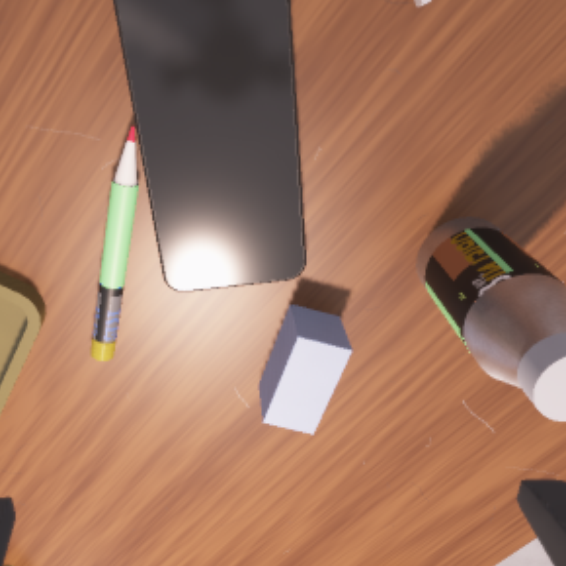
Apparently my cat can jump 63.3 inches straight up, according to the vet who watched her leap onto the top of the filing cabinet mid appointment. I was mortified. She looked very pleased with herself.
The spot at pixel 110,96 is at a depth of 10.9 inches.
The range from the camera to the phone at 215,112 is 10.9 inches.
